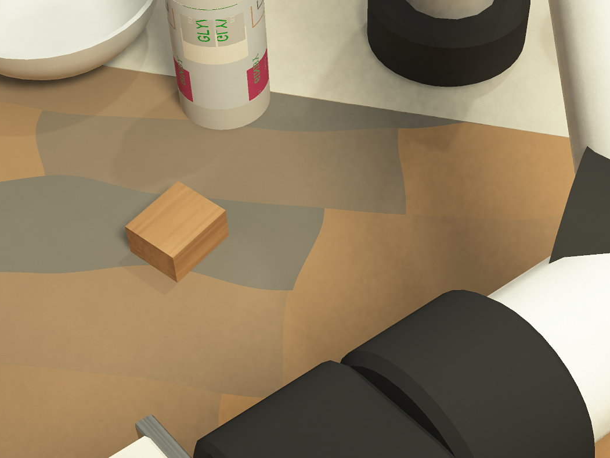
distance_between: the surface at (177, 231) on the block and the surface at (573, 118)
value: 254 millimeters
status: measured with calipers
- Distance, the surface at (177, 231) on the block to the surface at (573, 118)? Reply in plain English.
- It's 254 millimeters, as stated.
